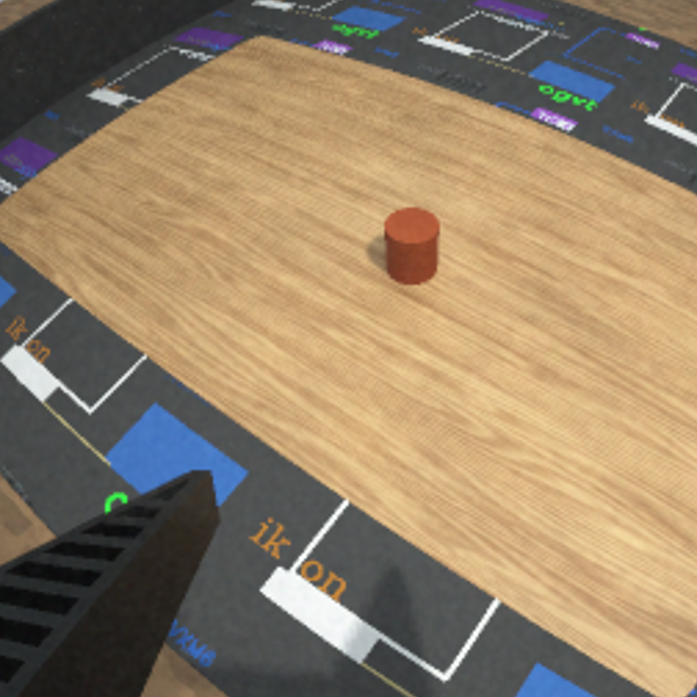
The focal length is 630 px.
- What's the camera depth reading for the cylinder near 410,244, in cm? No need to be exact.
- 40 cm
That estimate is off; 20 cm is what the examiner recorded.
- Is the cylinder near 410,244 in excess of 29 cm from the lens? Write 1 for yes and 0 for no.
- 0
